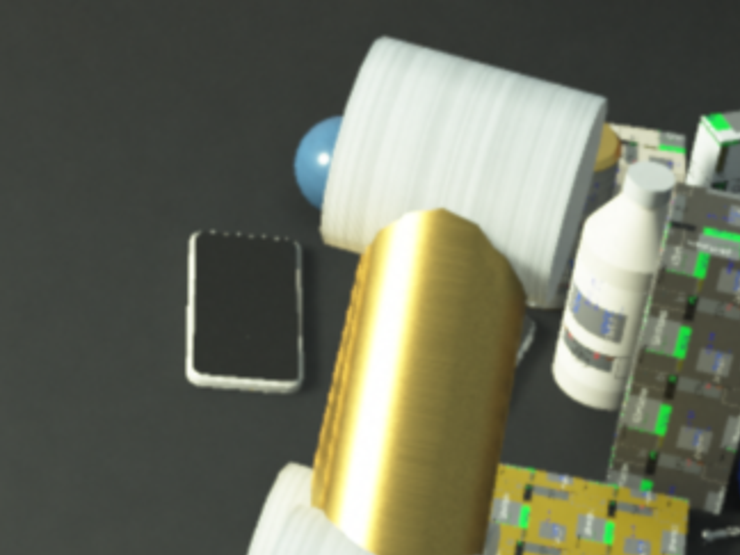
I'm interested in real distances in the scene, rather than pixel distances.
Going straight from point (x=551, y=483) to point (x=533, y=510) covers 0.1 feet.
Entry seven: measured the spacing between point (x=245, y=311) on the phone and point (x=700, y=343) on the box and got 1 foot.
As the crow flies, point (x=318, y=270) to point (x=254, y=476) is 0.7 feet.
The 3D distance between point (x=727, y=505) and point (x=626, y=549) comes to 0.3 feet.
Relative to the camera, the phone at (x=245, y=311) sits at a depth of 6.9 feet.
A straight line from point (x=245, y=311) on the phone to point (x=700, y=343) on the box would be 1 foot long.
